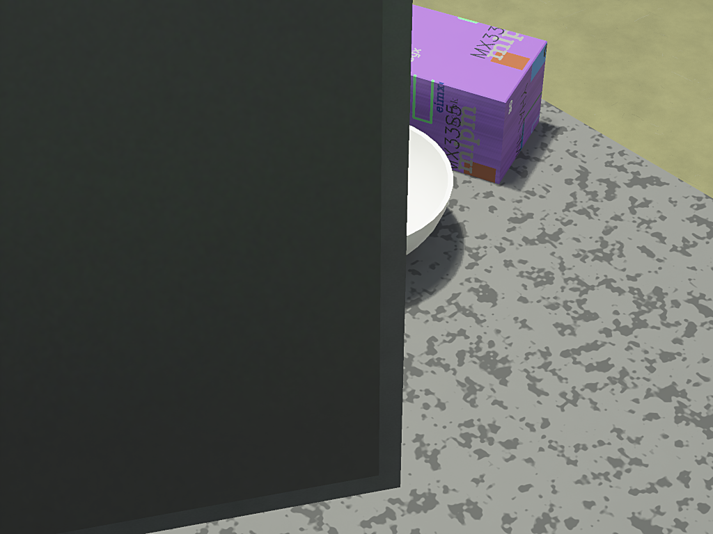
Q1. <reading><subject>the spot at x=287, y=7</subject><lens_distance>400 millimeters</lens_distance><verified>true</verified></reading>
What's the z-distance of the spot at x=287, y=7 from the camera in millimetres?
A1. 400 millimeters

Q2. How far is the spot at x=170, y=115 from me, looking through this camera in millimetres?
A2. 417 millimeters

